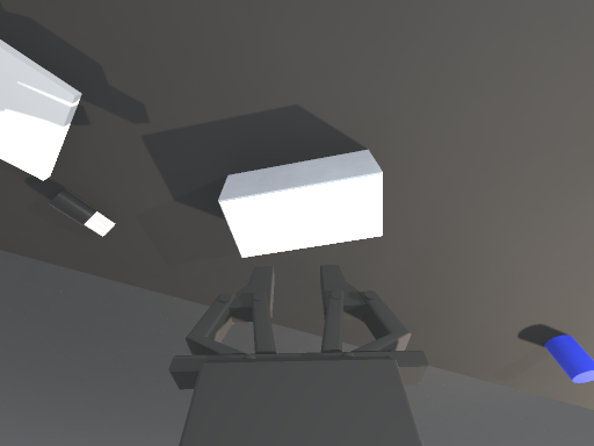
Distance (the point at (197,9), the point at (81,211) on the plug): 15.4 cm
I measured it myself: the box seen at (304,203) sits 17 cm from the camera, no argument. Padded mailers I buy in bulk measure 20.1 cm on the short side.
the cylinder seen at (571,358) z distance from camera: 31.6 cm
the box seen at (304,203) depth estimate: 17 cm
